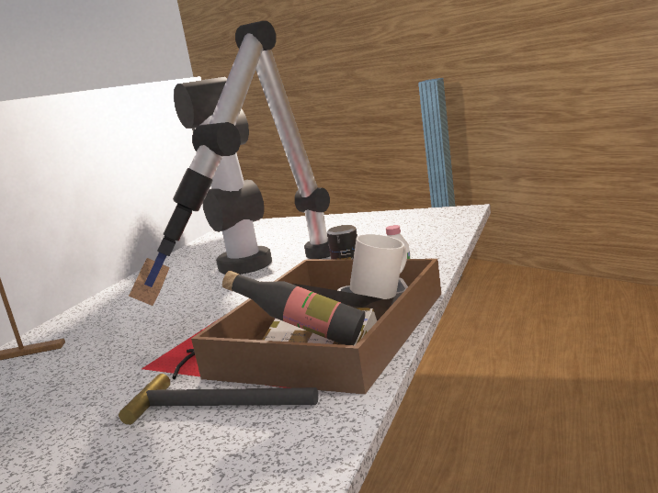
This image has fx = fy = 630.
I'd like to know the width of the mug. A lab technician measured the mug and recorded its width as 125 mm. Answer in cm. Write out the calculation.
True span ≈ 12.5 cm, as given
No estimate is needed, so the answer is 12.5 cm.
